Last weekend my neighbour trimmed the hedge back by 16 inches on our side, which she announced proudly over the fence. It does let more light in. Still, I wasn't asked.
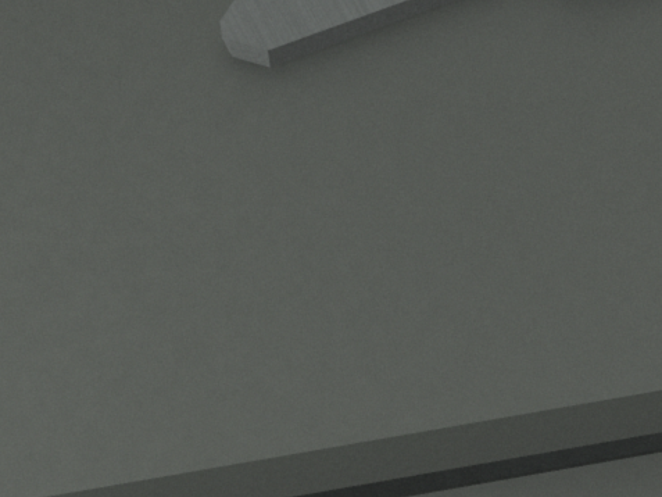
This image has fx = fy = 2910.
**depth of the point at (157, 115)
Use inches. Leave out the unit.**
11.7

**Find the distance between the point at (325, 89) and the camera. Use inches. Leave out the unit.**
11.7

